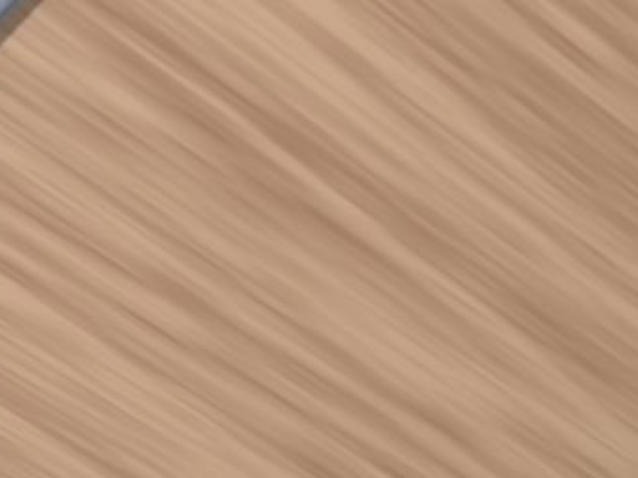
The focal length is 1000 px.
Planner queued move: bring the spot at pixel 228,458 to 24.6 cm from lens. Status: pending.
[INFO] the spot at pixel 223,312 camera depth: 18.5 cm
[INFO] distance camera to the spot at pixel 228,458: 19.4 cm
